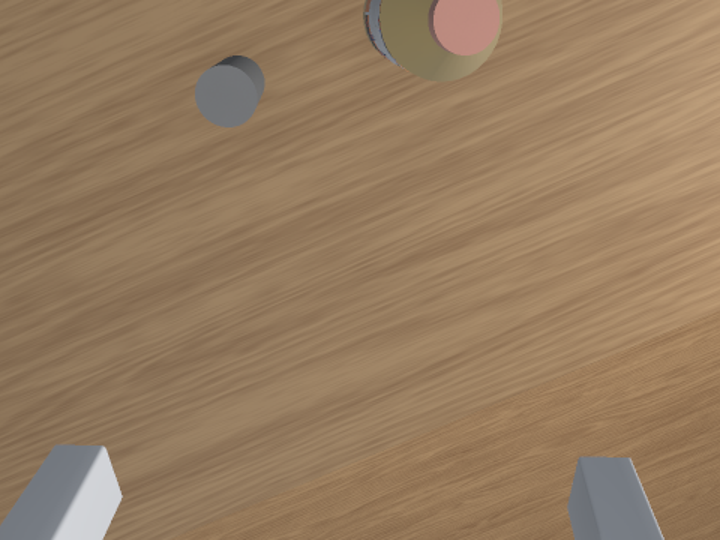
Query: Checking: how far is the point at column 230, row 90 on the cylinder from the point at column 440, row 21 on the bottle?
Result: About 13.4cm.
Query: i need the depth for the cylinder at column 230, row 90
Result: Maybe 35.9cm.
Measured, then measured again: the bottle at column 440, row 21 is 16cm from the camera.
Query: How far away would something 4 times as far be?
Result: That would be 64cm.
